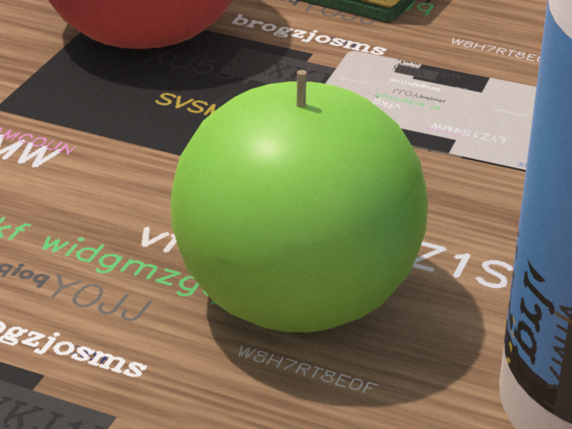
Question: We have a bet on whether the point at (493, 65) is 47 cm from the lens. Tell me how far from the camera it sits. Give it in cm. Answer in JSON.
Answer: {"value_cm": 54.1}

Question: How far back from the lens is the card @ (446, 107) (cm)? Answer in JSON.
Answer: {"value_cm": 51.5}

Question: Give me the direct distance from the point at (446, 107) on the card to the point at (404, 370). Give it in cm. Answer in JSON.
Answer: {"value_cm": 13.9}

